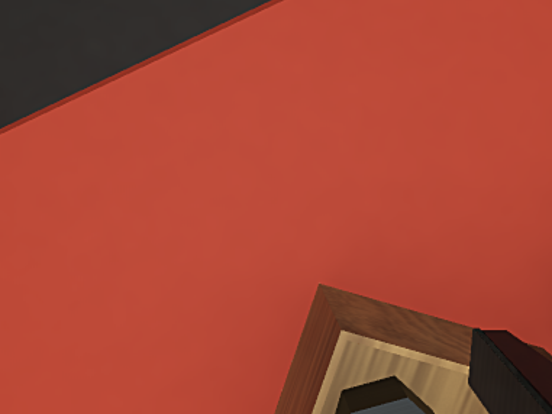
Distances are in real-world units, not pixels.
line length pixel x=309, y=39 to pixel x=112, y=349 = 6in
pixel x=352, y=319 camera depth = 10in
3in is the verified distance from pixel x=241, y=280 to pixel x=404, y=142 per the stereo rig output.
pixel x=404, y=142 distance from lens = 10in
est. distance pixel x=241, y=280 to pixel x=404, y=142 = 3in
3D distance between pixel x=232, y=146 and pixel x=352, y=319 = 3in
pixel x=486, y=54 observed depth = 10in
